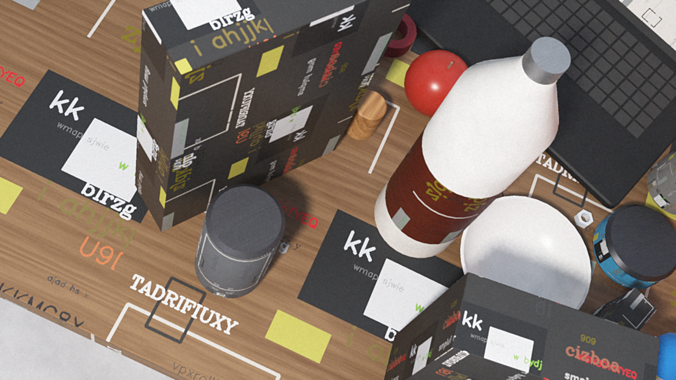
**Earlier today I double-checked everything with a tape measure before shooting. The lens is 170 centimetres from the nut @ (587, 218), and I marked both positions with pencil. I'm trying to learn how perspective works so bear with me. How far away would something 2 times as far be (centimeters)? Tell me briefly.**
Going by the figure you gave, it's 340 centimetres.

